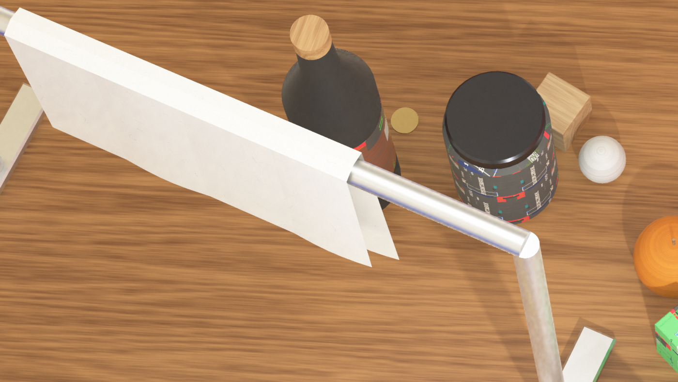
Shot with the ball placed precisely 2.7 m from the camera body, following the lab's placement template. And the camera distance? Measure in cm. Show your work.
Distance from the camera ≈ 270.0 cm (as stated)
No estimate is needed, so the answer is 270.0 cm.
